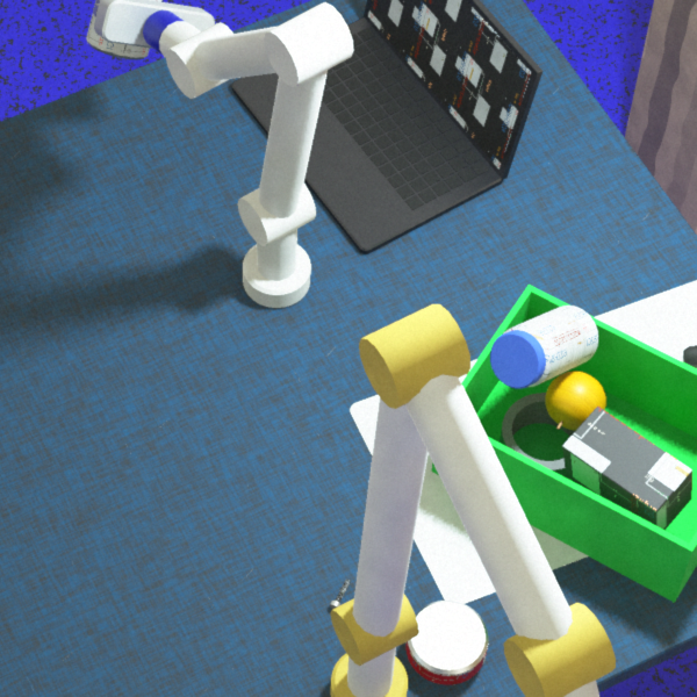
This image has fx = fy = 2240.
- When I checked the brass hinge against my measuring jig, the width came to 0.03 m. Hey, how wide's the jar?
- 0.06 m.
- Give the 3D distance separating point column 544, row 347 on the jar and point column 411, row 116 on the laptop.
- 0.49 m.
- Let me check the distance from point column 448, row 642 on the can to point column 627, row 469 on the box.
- 0.26 m.
